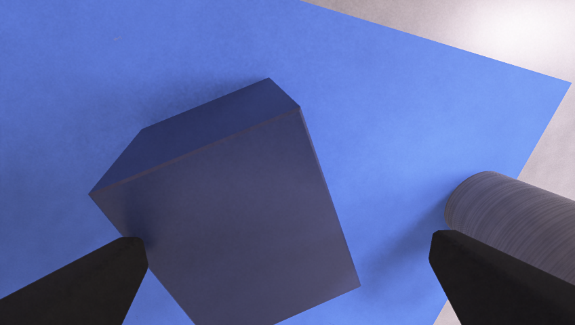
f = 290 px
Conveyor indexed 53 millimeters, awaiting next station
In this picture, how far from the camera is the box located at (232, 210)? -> Approximately 87 millimeters.
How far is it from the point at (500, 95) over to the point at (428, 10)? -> Close to 67 millimeters.
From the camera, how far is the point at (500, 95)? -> The depth is 162 millimeters.
